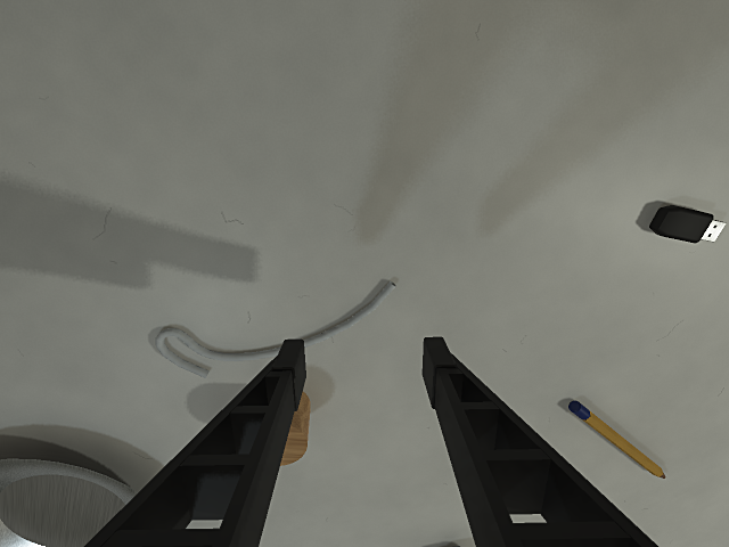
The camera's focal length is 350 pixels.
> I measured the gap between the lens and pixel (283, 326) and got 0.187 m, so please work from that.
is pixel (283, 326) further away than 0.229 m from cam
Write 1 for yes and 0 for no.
0
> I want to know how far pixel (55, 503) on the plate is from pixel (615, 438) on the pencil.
I get 0.372 m.
